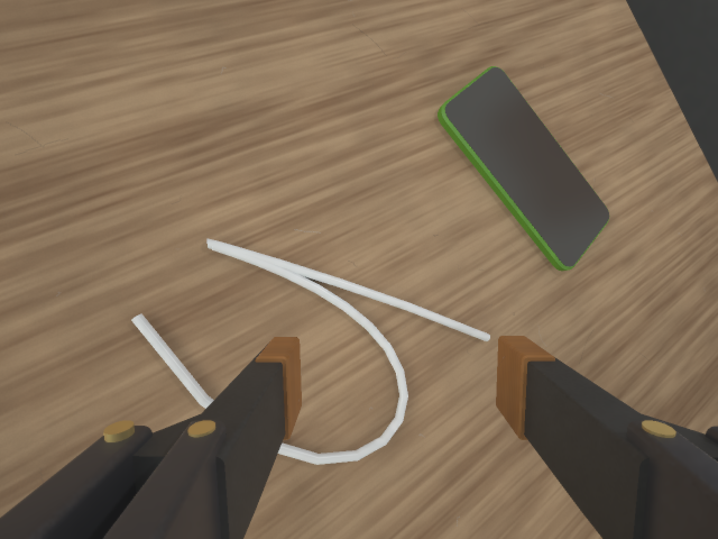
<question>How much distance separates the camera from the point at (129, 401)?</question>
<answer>Approximately 168 mm.</answer>
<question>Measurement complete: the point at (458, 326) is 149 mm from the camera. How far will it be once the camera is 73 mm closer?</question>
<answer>It works out to 76 mm.</answer>
